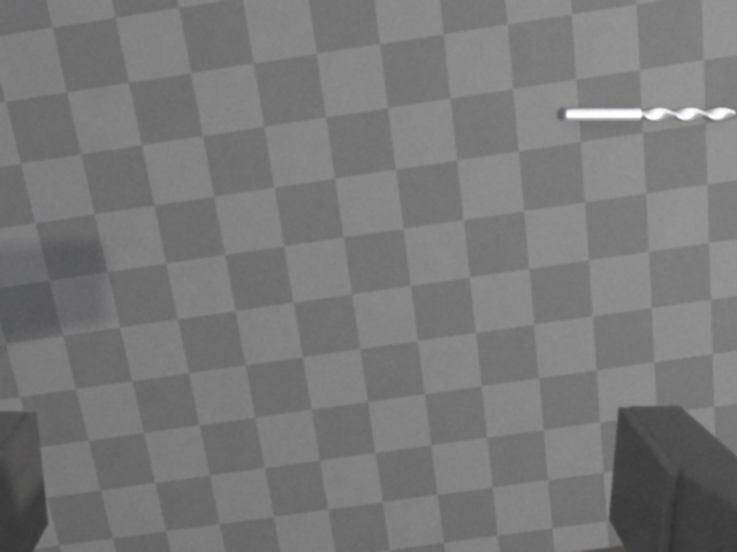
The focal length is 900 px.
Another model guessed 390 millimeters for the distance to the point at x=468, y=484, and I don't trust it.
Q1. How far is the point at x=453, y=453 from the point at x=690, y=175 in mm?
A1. The direct distance between the point at x=453, y=453 and the point at x=690, y=175 works out to 125 millimeters.

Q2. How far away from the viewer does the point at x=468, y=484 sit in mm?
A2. In camera coordinates, the point at x=468, y=484 has a depth of 330 millimeters.

